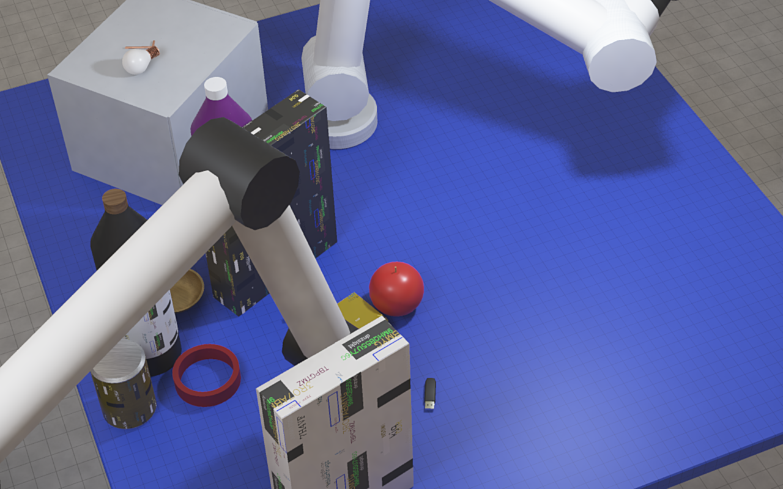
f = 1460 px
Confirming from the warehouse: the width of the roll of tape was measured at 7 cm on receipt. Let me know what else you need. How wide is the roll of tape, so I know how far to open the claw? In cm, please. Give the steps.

True span ≈ 7.0 cm (as stated)
Answer: 7.0 cm
